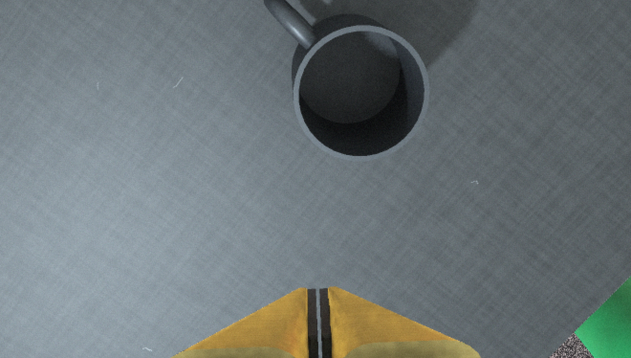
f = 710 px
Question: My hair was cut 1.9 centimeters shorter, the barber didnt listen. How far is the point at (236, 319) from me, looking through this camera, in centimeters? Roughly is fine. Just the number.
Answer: 53

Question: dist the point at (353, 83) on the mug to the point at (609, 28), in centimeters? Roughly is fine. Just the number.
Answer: 18

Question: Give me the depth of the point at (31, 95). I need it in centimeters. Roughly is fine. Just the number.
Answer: 48

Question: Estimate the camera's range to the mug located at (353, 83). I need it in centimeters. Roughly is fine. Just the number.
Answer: 48

